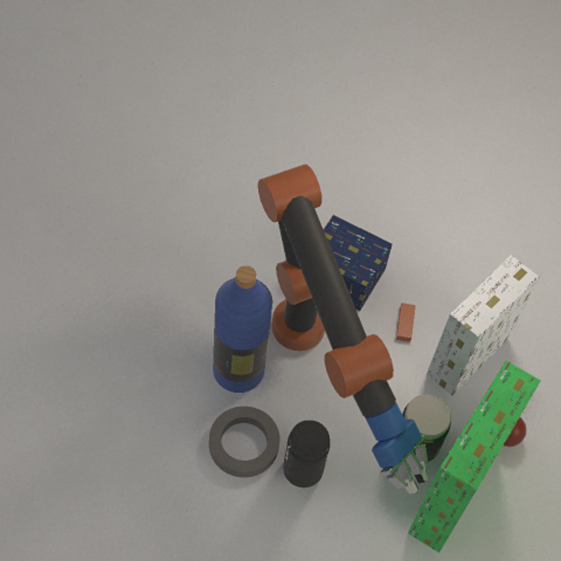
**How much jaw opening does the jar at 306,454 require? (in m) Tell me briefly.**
Maybe 0.06 m.

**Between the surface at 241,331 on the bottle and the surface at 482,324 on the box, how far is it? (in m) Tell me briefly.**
The distance is about 0.38 m.

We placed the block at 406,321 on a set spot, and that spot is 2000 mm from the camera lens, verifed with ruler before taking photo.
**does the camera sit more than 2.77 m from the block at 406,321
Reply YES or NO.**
NO

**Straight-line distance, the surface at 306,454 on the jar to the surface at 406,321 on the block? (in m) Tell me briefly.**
0.37 m

